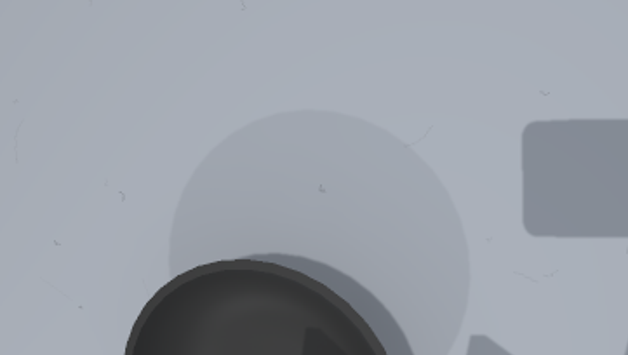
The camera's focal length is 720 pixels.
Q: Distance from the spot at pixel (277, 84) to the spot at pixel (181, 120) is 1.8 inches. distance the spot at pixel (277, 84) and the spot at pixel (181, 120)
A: 1.8 inches
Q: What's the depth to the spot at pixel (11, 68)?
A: 12.9 inches
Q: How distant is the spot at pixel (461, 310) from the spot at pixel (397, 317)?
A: 1 inch
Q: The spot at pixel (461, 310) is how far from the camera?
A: 10.6 inches
